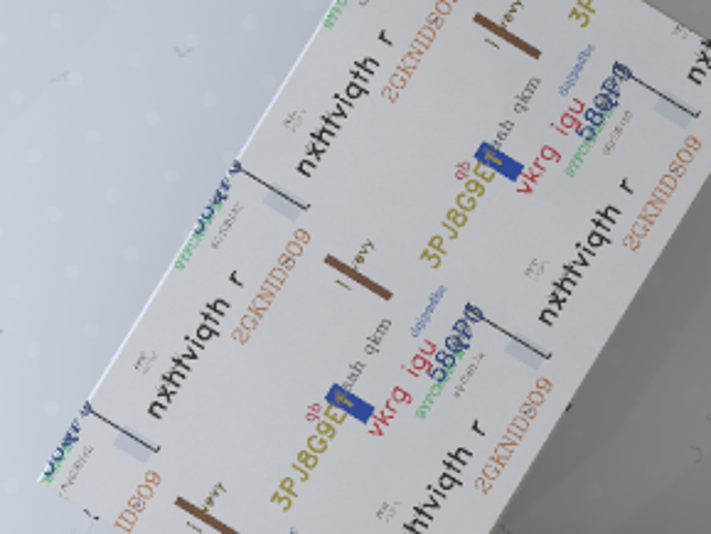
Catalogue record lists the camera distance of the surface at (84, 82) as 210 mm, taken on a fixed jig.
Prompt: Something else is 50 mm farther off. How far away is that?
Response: 260 mm.

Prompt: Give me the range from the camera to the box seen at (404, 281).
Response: Approximately 151 mm.

